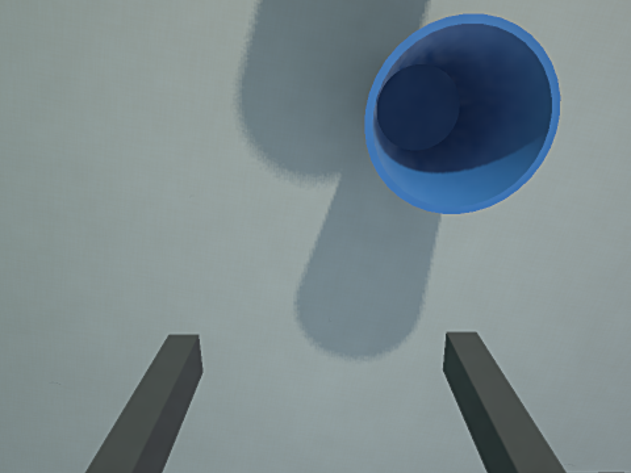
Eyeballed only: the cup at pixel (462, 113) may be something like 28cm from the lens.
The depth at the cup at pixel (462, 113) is 23cm.
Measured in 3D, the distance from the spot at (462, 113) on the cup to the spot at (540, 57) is 8cm.
